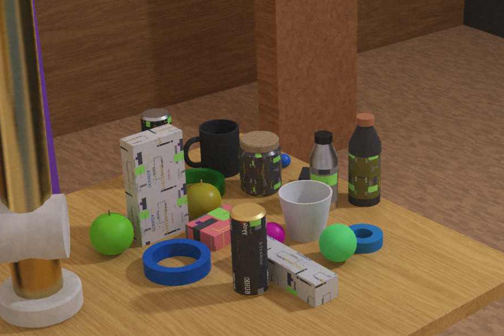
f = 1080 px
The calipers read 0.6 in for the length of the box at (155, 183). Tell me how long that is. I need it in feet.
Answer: That 0.6 in doesn't fit this picture. I'd estimate 0.6 feet.
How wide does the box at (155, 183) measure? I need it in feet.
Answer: 0.3 feet
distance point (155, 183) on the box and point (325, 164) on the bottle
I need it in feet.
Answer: 0.9 feet
